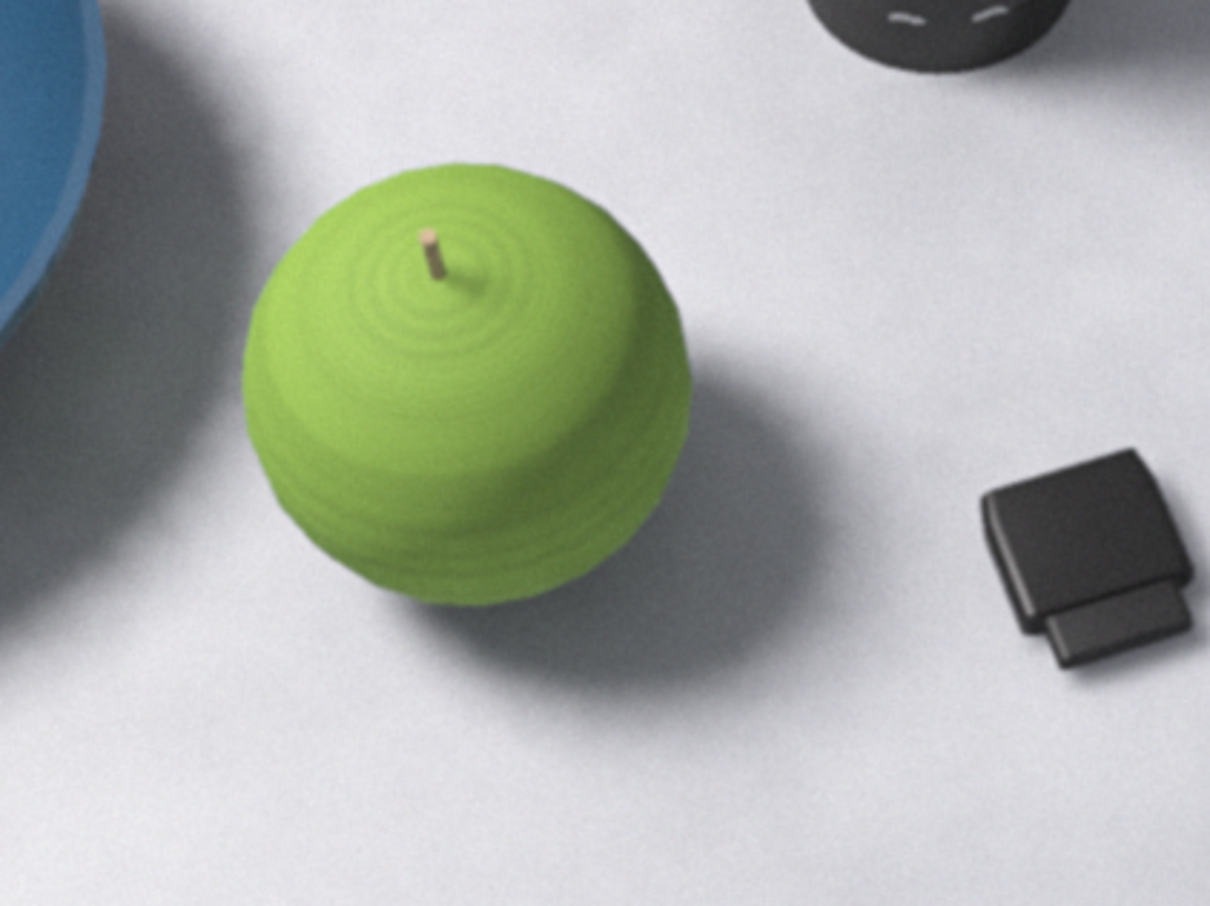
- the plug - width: 3 centimeters
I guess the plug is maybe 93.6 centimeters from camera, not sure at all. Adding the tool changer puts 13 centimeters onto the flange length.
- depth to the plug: 49.7 centimeters
